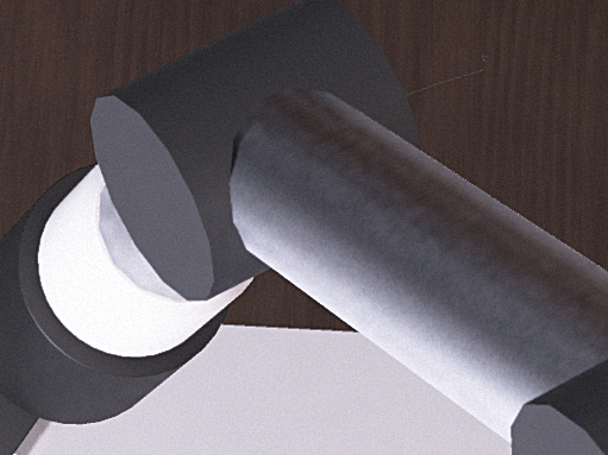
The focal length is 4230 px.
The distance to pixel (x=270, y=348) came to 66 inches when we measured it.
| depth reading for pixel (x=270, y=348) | 66 inches |
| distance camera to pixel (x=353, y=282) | 38 inches |
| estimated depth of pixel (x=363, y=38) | 40 inches |
